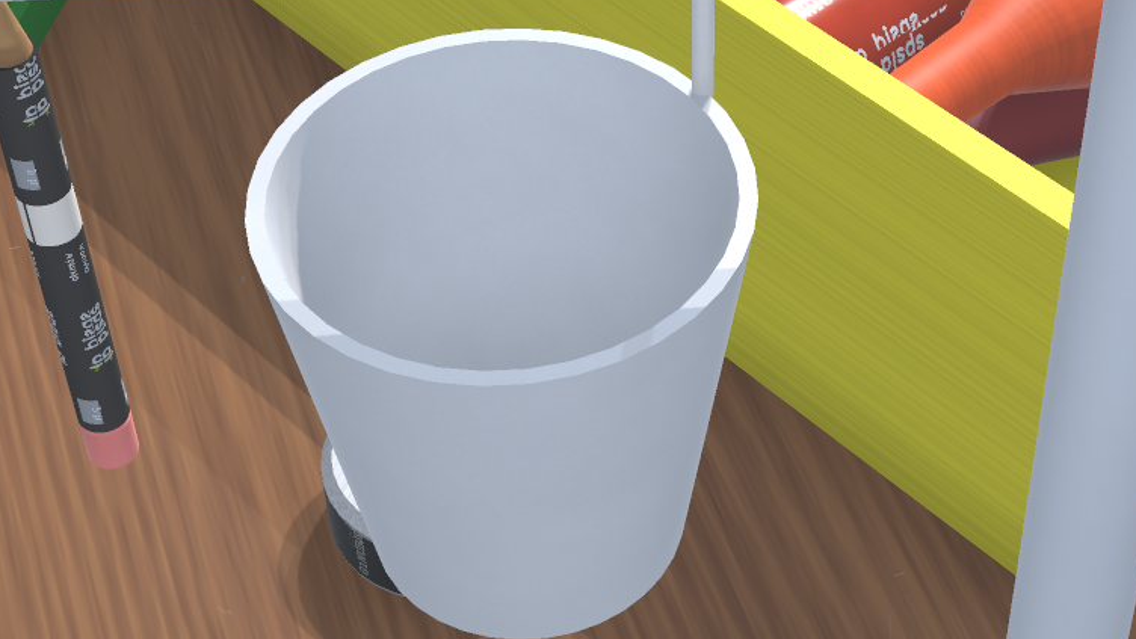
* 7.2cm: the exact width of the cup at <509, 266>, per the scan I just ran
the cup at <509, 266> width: 7.2cm.
